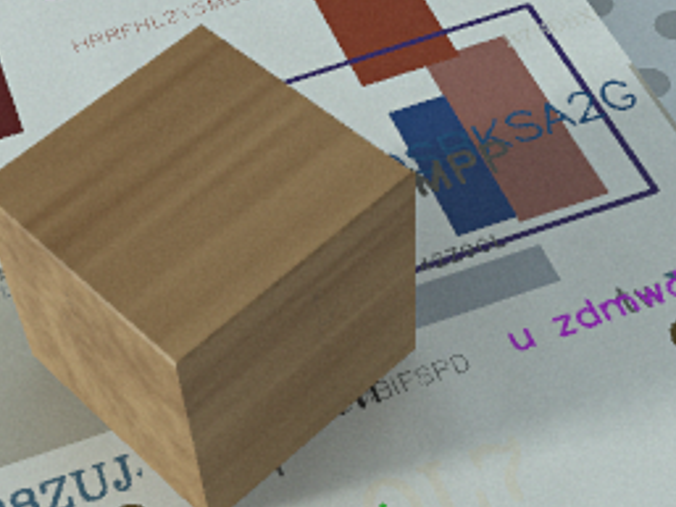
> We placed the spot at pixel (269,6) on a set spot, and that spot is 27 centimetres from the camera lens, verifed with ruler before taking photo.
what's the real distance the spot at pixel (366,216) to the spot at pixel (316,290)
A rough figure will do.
1 centimetre.
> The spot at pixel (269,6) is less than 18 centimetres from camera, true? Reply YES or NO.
NO.
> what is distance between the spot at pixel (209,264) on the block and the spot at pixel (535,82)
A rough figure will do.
9 centimetres.
